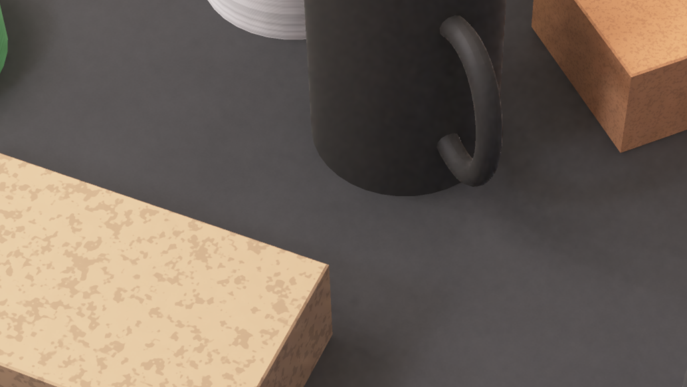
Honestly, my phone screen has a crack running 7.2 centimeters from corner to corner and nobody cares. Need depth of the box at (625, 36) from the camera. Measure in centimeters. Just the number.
71.8

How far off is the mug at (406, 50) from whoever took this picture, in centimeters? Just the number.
66.3

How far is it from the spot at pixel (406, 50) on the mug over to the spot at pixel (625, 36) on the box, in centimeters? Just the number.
10.6

